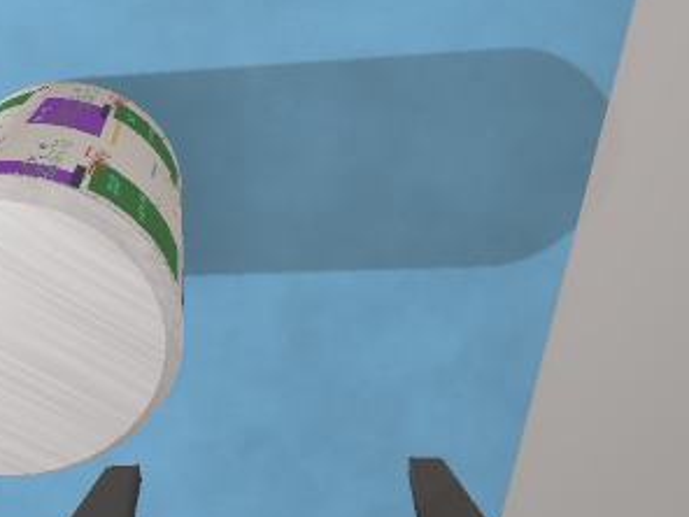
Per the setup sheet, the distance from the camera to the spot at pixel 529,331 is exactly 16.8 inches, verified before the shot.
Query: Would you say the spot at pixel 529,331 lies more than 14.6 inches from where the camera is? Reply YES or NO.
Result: YES.
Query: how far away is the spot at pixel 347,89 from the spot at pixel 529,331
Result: 7.2 inches.
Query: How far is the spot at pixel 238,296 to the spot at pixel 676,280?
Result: 10.1 inches.
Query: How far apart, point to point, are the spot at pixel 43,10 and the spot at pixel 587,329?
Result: 13.5 inches.
